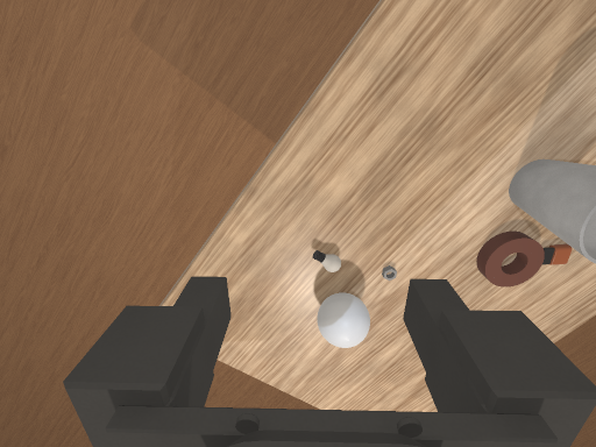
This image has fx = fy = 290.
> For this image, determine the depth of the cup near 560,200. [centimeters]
26.7 centimetres
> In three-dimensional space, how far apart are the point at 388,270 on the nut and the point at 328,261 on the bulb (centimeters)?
8.2 centimetres
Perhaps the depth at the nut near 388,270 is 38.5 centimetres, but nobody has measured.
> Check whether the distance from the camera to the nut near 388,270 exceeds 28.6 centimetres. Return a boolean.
true
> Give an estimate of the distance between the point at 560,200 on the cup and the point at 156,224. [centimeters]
115.1 centimetres
